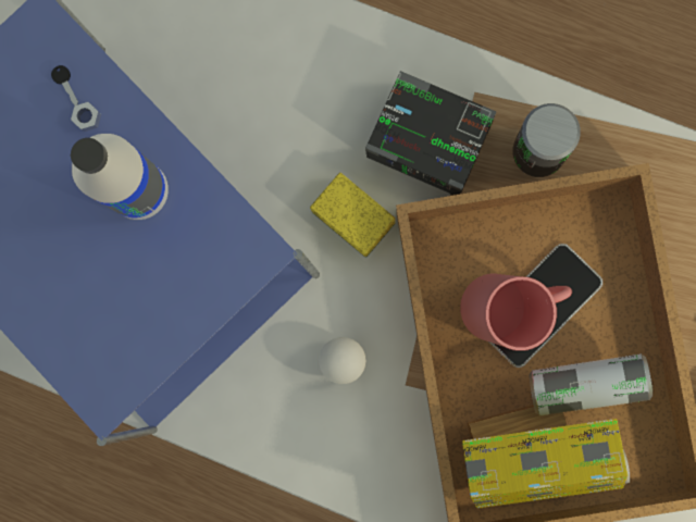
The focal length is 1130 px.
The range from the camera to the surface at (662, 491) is 1356 mm.
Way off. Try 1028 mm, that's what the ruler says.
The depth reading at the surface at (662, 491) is 1028 mm.
